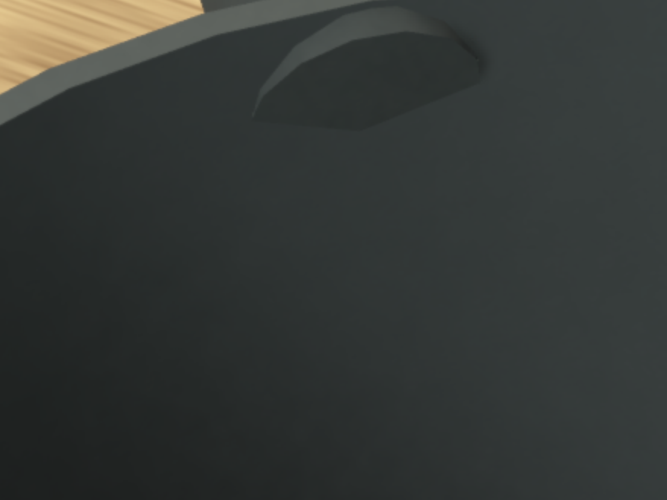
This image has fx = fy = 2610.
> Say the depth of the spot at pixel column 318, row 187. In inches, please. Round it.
9 inches
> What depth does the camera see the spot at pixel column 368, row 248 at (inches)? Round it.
10 inches
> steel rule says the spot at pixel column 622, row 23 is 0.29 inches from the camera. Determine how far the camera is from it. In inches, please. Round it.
It looks closer to 9 inches, so I'd double-check that 0.29 inches.
